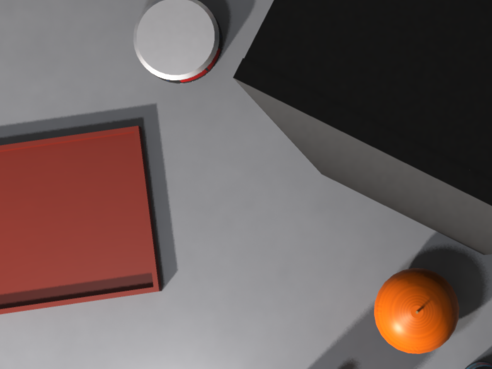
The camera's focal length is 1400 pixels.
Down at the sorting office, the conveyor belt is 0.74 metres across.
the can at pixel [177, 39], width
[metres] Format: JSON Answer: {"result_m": 0.09}
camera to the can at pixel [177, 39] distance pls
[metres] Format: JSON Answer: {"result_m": 1.38}
